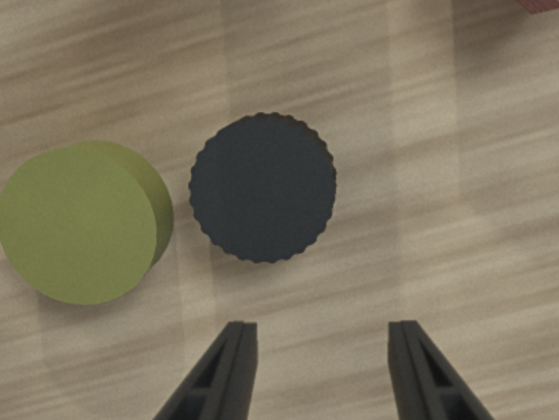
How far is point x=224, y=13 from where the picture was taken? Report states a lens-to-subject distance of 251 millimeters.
251 millimeters.
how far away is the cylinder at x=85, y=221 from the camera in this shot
248 millimeters.
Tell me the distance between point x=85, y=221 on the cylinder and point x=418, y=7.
141 millimeters.
